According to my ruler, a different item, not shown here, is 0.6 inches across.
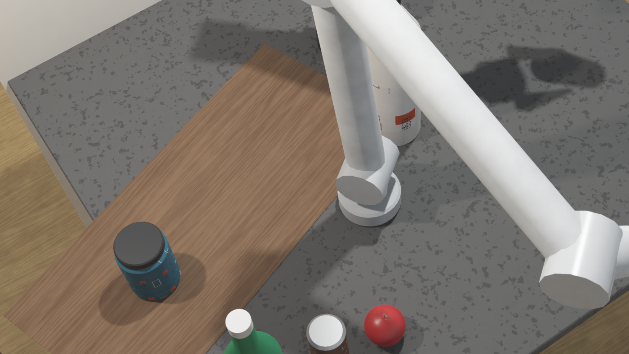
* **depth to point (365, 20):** 41.8 inches
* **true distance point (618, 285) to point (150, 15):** 38.2 inches
